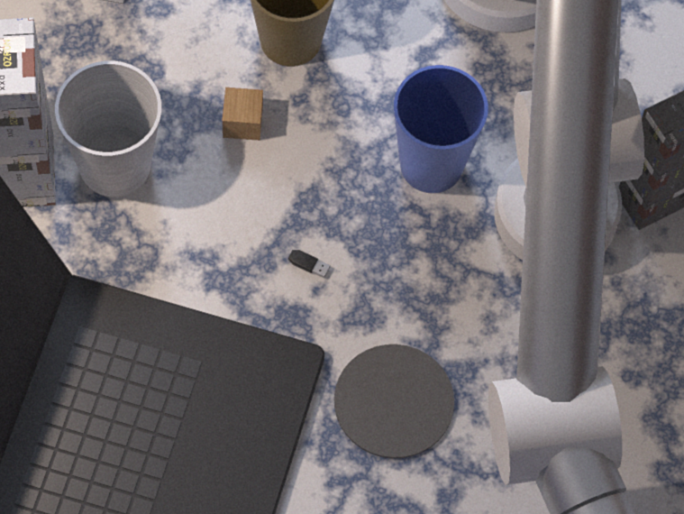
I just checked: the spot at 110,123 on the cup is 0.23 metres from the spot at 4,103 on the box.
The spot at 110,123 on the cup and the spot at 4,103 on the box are 0.23 metres apart.
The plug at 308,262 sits 2.32 metres from the camera.
